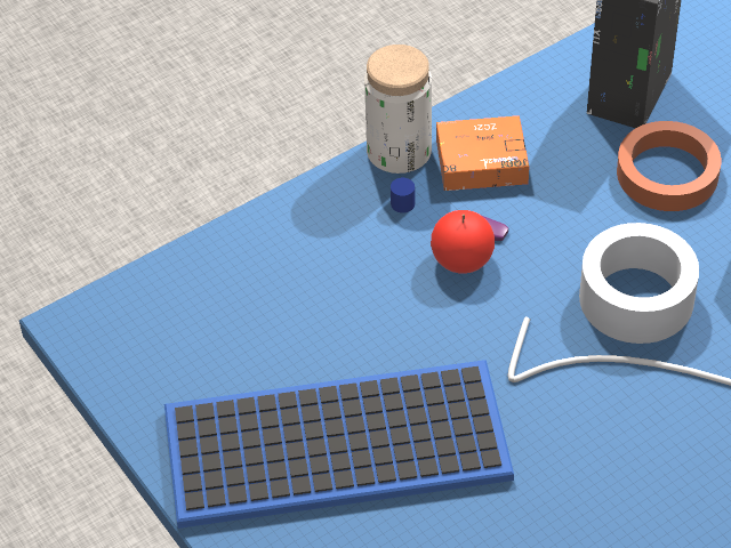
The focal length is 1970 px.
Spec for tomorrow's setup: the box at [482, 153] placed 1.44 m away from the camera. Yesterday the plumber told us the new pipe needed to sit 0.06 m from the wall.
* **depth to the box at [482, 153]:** 1.98 m
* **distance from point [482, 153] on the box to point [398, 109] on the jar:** 0.11 m
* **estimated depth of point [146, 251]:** 2.98 m
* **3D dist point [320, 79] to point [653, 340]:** 1.45 m
